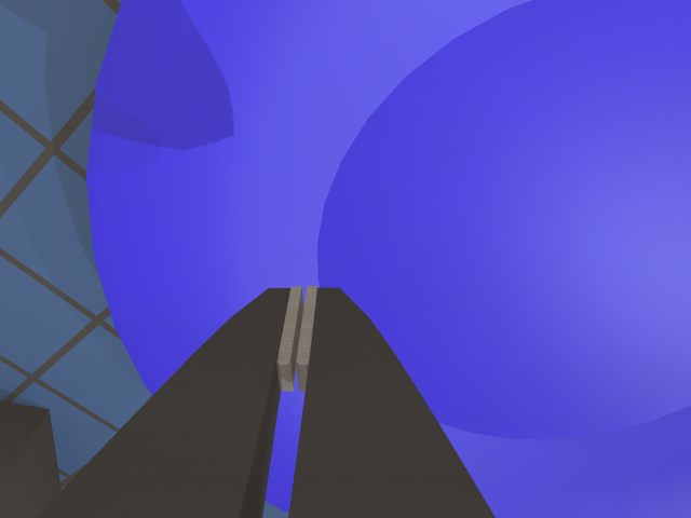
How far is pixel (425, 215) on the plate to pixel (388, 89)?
4 cm
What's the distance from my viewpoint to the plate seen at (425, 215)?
14 cm
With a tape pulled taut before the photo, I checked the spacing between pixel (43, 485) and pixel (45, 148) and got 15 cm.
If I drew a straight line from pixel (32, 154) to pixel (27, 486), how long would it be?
13 cm
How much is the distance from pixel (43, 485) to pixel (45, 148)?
15 cm
